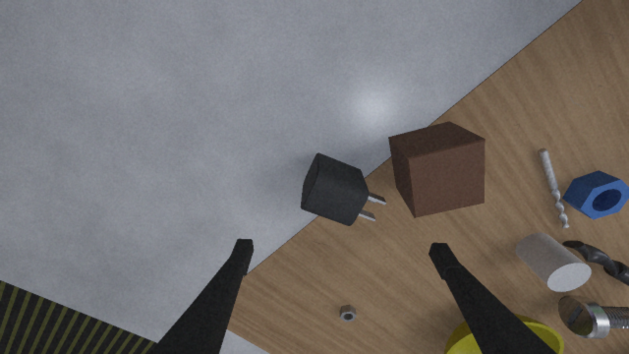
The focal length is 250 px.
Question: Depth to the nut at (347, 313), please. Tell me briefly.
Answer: Its depth is about 0.216 m.

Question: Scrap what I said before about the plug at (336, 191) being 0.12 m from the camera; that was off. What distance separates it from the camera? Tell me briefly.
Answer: The depth is 0.131 m.

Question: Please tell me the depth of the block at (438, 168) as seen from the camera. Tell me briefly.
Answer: It's about 0.124 m away.

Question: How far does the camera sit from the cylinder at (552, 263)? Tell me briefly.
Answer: The depth is 0.165 m.

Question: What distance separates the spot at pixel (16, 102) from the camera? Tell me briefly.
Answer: Roughly 0.149 m.

